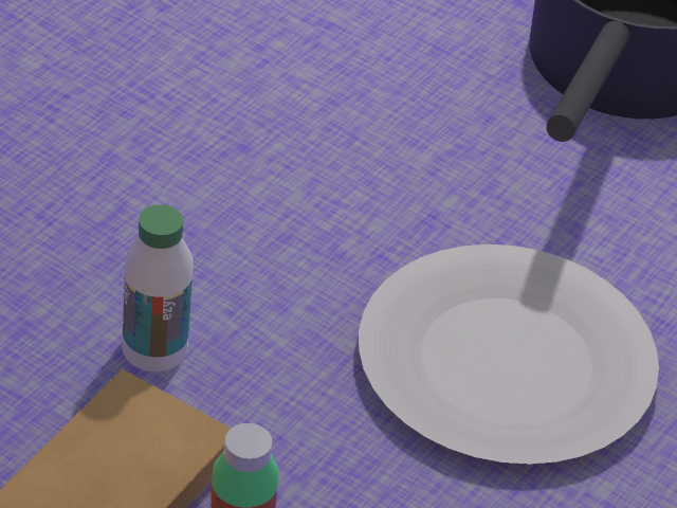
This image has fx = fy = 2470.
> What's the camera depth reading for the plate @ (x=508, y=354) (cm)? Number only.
178
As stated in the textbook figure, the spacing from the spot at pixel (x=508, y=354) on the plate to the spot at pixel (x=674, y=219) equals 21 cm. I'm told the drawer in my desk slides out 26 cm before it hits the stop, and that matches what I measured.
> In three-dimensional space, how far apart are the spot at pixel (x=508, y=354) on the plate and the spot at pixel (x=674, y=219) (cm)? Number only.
21
